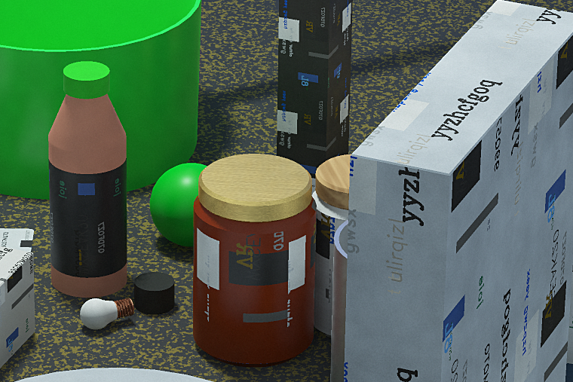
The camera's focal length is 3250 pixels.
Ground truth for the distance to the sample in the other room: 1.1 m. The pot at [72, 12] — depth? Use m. 2.42 m
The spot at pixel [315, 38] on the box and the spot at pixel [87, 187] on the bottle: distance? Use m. 0.21 m
